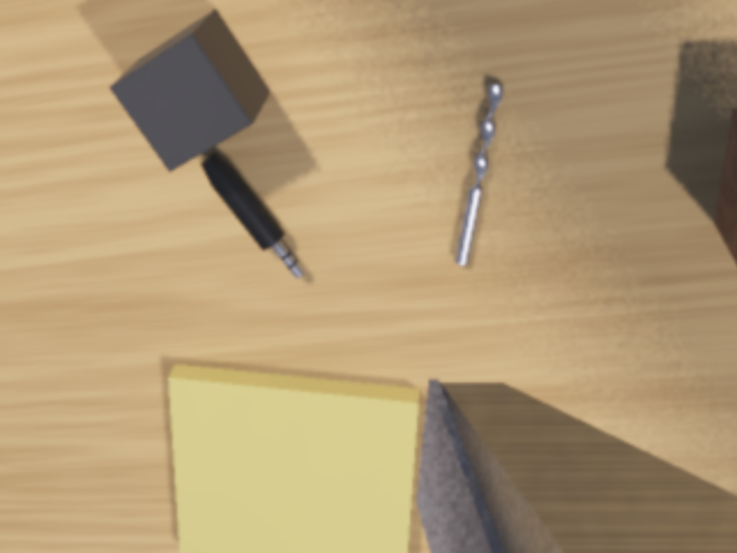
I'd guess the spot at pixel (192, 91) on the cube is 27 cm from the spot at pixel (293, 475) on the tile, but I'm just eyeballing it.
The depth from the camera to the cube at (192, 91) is 24.1 cm.
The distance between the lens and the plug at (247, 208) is 27.8 cm.
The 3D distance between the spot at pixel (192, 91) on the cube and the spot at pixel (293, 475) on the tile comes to 14.4 cm.
